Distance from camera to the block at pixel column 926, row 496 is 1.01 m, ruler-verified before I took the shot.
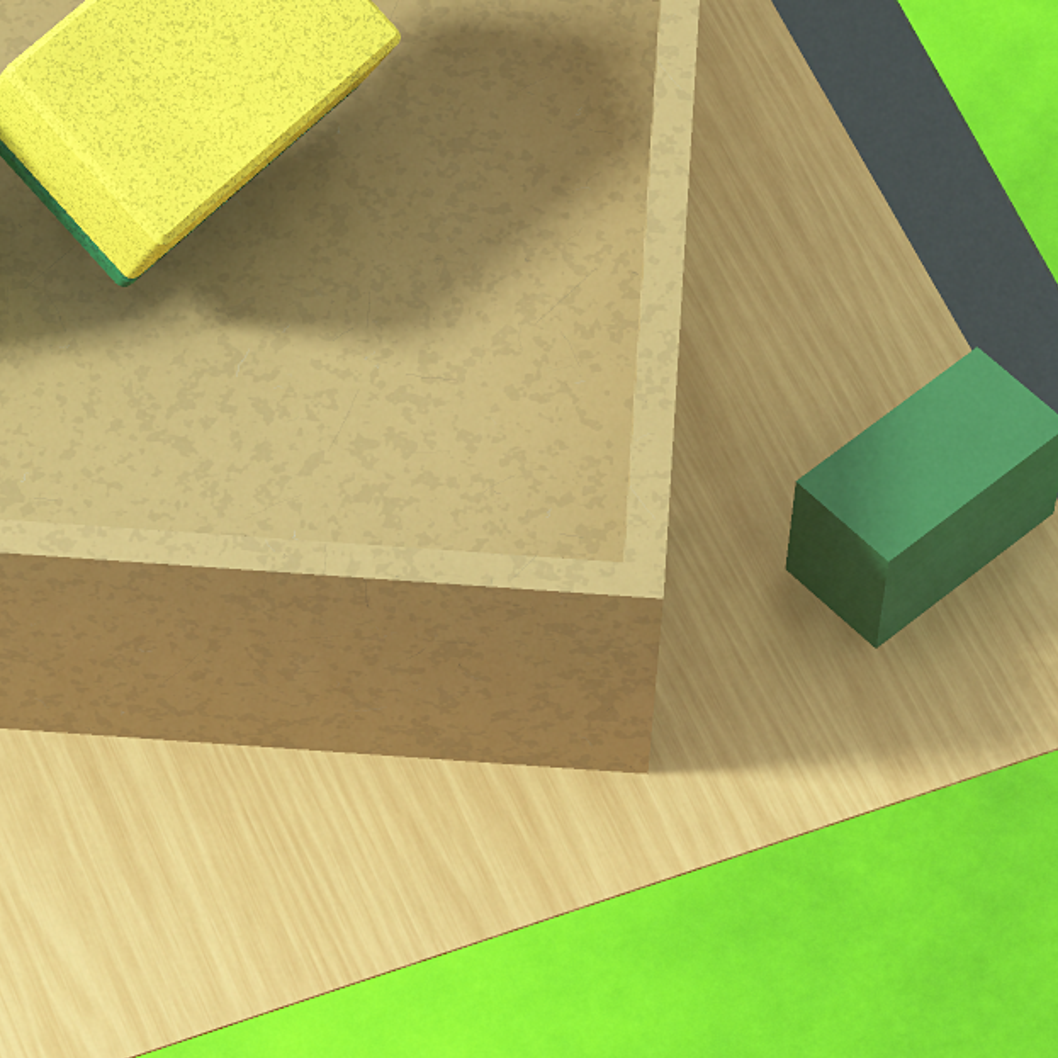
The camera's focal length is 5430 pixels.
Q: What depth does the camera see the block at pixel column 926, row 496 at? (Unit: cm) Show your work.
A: Distance: about 101.0 cm, as given
There's nothing to calculate: the depth is 101.0 cm.
